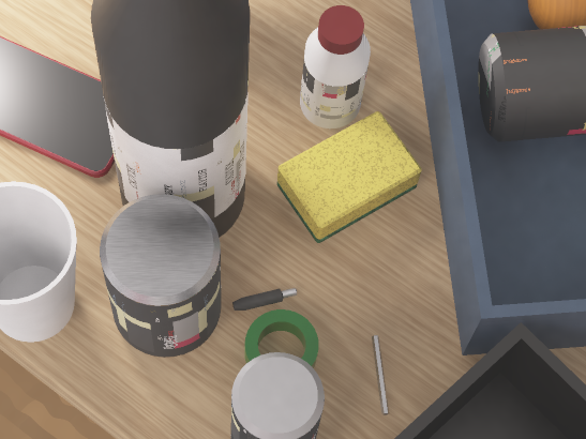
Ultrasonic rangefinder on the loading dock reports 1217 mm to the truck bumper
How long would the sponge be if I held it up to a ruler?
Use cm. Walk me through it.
Depth: about 95.4 cm
Edge pixels: (292, 208), (403, 144)
Apparent size = sqrt((403 - 292)^2 + (208 - 144)^2) = 128 px
Focal length: about 1370 px
Actual size = depth * apparent size / focal length = 95.4 * 128 / 1370 = 8.9 cm
